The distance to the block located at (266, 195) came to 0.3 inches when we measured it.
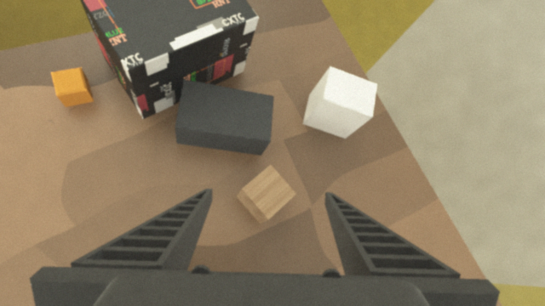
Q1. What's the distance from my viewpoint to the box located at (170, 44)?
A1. 8.4 inches

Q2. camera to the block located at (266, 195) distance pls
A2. That 0.3 inches doesn't fit this picture. I'd estimate 9.6 inches.

